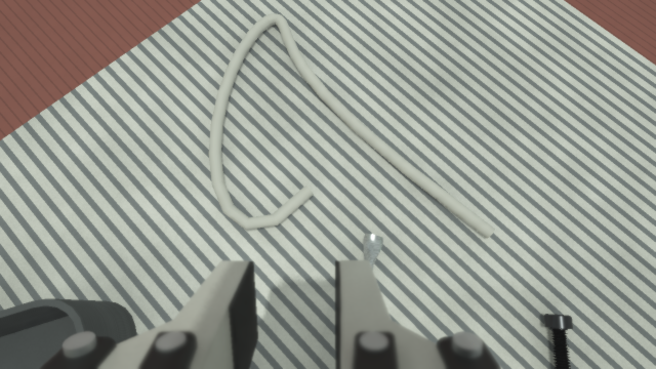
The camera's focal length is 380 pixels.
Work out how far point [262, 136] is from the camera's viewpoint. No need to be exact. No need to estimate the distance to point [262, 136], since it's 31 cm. 31 cm
